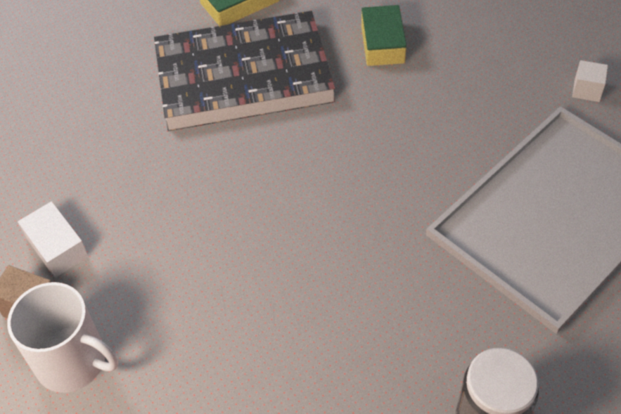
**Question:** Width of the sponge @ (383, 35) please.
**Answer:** Roughly 2.4 in

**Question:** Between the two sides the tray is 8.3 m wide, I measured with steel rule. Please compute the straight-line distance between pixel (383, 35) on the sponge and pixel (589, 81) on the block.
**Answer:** Roughly 12 in

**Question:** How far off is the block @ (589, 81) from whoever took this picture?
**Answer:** Roughly 50.7 in

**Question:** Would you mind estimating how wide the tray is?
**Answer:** That 8.3 m doesn't fit this picture. I'd estimate 8.3 in.

